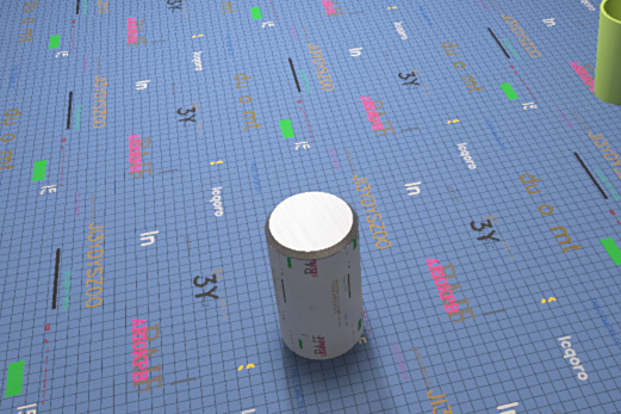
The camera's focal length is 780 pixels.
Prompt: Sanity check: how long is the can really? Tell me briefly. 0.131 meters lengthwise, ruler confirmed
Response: 0.131 meters.

